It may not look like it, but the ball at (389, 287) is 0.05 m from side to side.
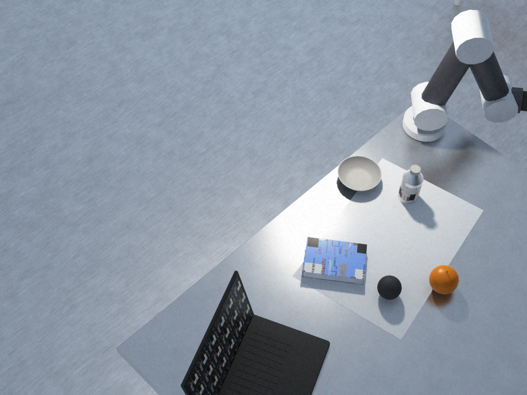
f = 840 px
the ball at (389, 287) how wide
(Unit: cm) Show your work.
True size ≈ 5.0 cm, as given
Answer: 5.0 cm
